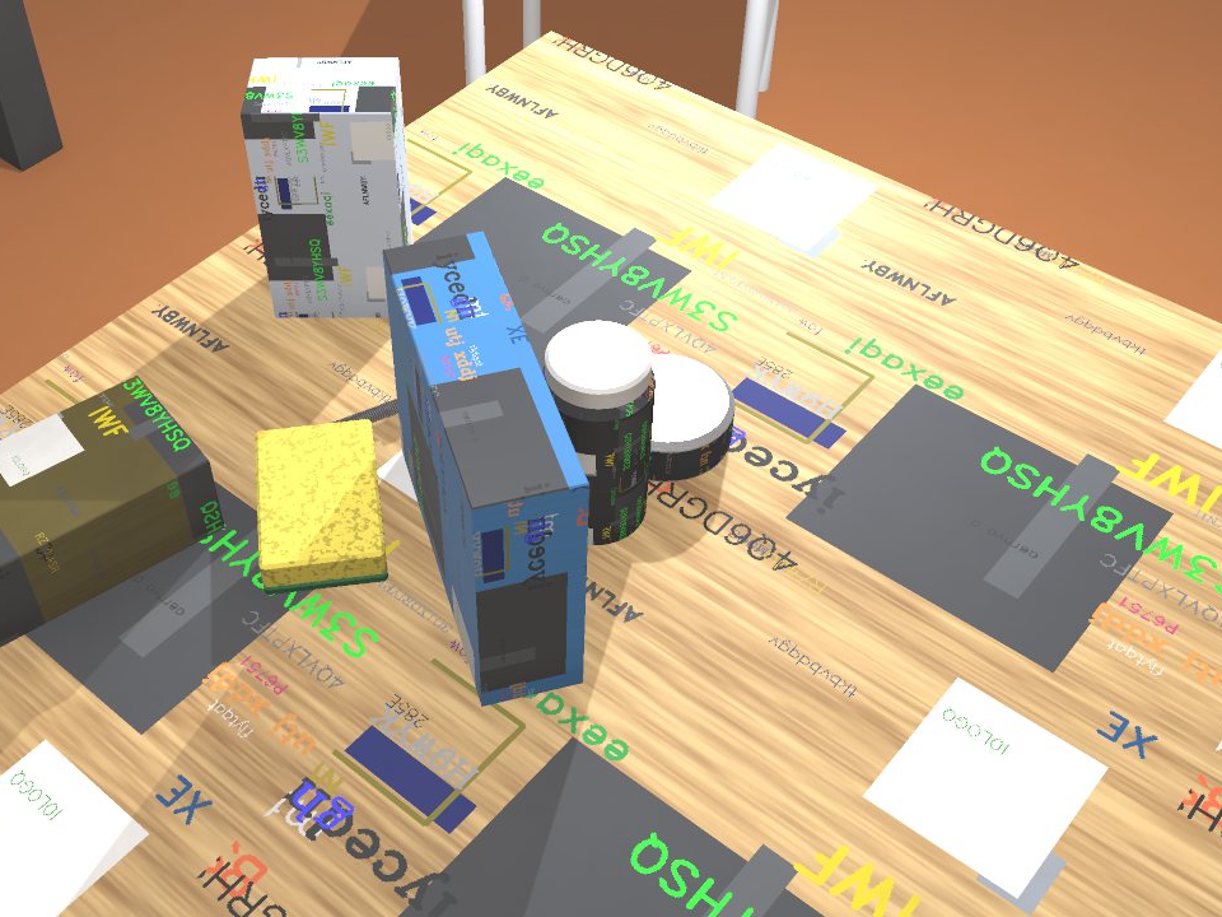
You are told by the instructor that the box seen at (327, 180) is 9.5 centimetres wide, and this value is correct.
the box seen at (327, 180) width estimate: 9.5 centimetres
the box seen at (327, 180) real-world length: 16.7 centimetres
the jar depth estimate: 78.3 centimetres
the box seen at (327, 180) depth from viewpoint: 92 centimetres
